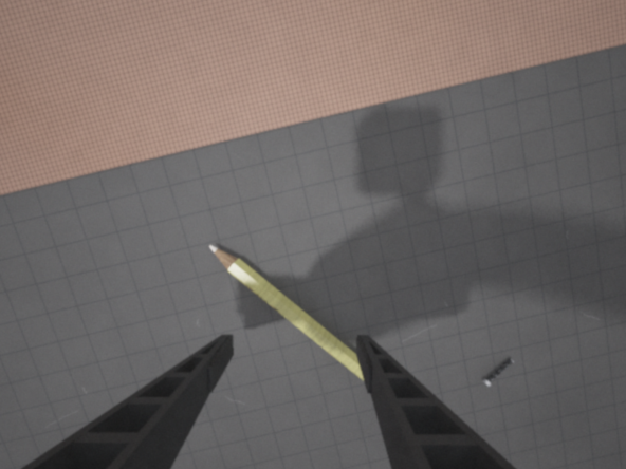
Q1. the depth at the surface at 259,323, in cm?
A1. Its depth is about 14.5 centimetres.

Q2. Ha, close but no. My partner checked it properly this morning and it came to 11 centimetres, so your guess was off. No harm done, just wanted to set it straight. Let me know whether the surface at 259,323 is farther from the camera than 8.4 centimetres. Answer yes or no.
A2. Yes.

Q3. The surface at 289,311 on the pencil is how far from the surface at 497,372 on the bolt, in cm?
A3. 10.2 centimetres

